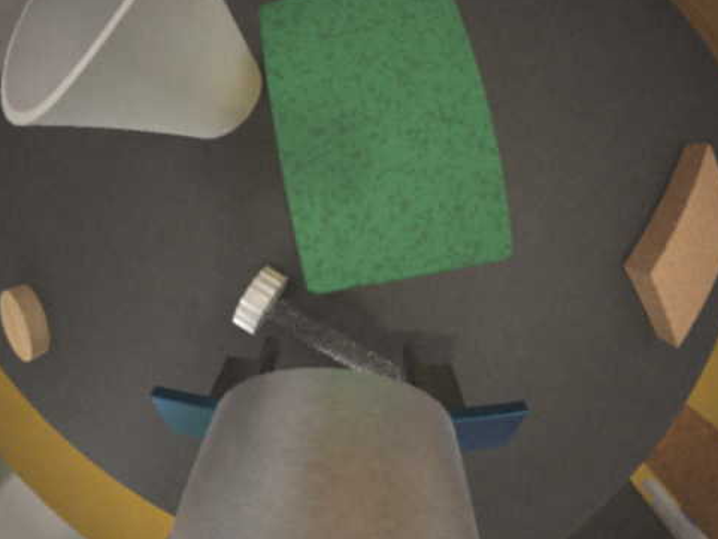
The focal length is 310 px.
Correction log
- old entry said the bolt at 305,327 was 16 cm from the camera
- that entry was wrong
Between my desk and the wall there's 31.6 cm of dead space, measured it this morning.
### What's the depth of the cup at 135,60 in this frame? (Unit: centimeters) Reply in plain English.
4.3 cm.

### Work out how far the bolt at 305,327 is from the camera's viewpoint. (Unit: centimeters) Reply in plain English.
I'd say 12.5 cm.

